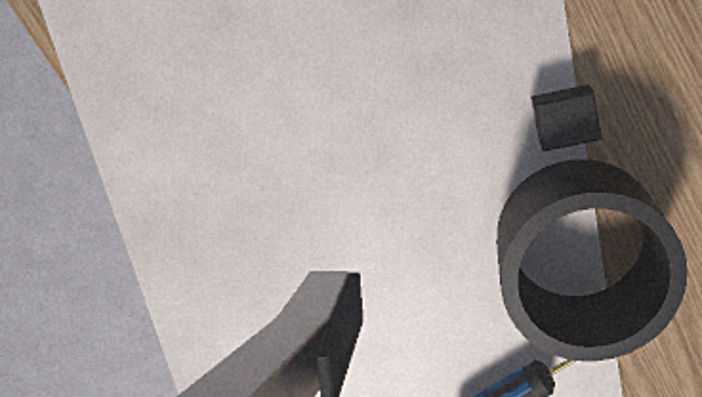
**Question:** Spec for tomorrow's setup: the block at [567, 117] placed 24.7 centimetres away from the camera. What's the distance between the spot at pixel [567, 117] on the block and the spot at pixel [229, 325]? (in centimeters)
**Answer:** about 23.1 centimetres

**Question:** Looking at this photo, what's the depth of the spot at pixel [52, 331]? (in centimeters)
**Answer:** about 141.4 centimetres

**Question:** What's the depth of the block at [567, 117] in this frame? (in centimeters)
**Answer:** about 30 centimetres

